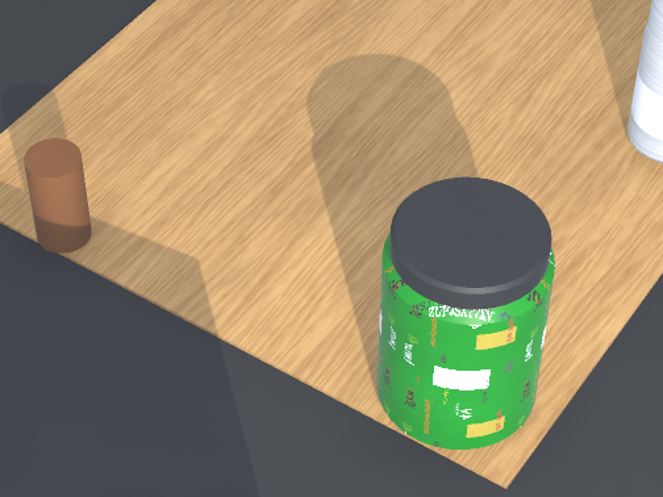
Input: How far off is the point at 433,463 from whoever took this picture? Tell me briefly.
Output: 90 cm.
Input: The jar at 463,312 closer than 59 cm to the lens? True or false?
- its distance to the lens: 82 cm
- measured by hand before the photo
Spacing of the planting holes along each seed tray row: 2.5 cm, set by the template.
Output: false
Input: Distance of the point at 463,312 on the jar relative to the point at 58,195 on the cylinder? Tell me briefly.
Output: It comes to 26 cm.
